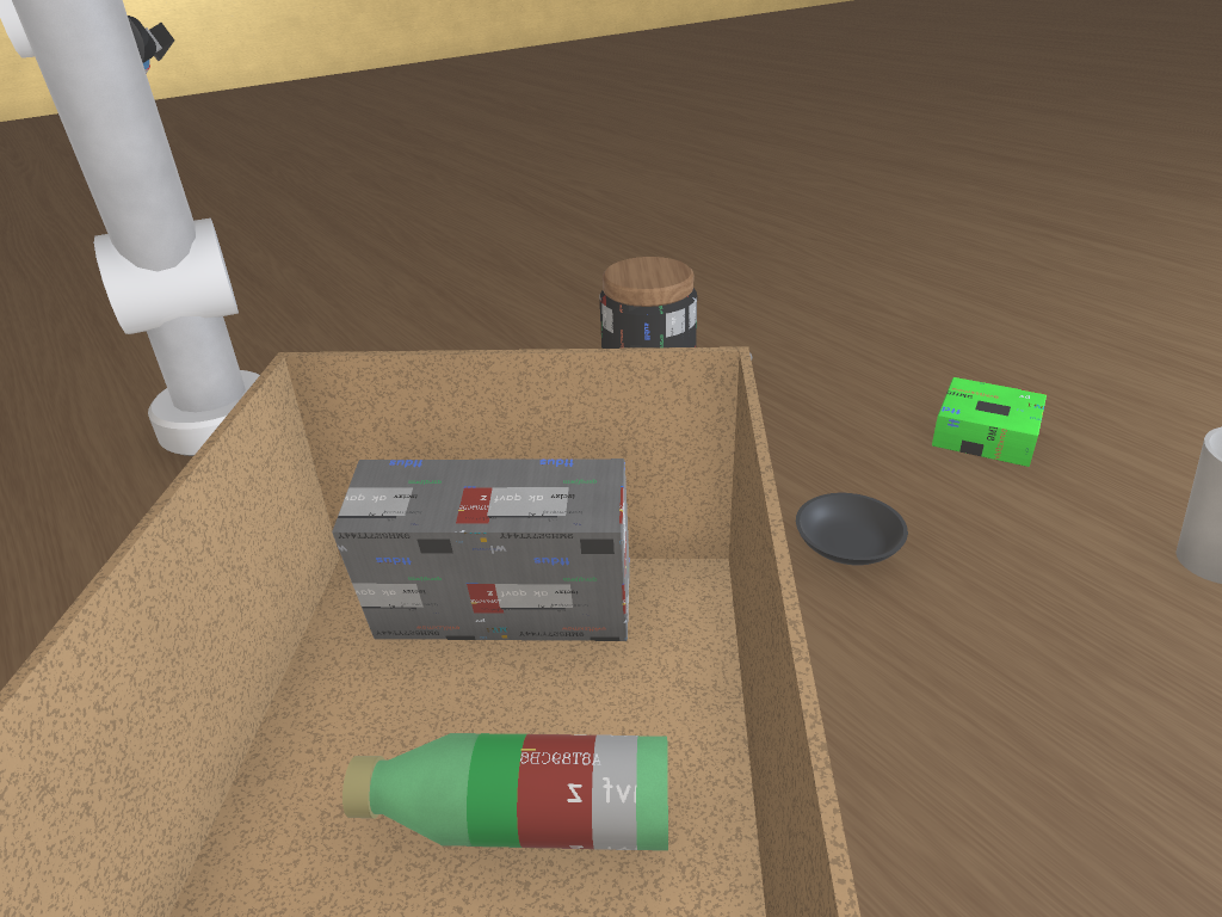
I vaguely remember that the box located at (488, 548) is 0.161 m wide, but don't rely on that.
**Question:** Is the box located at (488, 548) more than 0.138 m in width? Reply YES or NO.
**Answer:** NO

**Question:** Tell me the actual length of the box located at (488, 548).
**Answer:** It comes to about 0.17 m.

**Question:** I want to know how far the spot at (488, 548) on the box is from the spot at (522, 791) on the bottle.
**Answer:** It's about 0.142 m.

